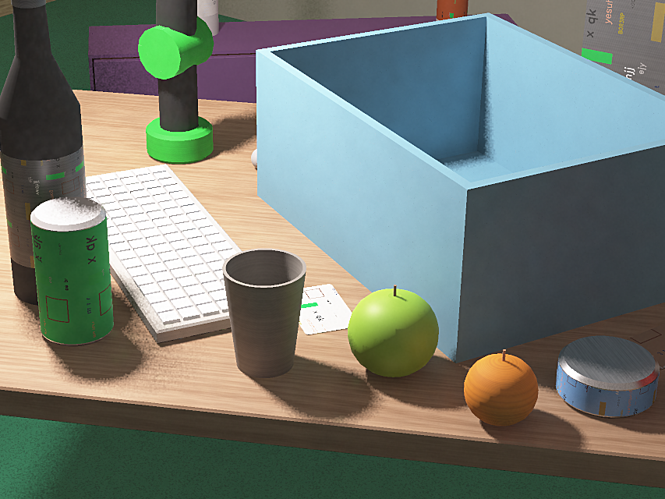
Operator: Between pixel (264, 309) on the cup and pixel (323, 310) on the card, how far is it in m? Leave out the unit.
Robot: 0.155
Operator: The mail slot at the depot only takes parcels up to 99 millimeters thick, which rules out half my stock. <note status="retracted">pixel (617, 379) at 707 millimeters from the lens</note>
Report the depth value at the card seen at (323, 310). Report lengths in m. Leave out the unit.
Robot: 1.293
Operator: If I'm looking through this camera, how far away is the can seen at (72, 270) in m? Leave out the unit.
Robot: 1.19
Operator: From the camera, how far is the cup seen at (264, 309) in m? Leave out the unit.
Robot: 1.146
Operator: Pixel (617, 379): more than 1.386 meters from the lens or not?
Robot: No
